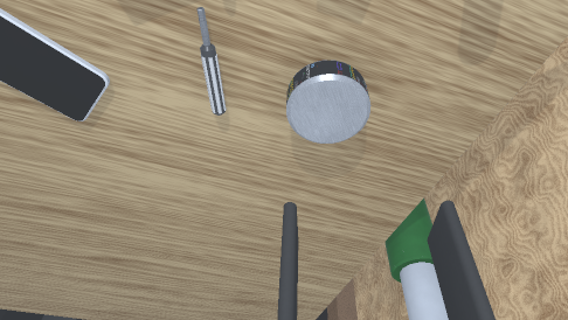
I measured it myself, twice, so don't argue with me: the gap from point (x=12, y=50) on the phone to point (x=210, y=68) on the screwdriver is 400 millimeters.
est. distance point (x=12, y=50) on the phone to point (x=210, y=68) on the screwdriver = 400 millimeters
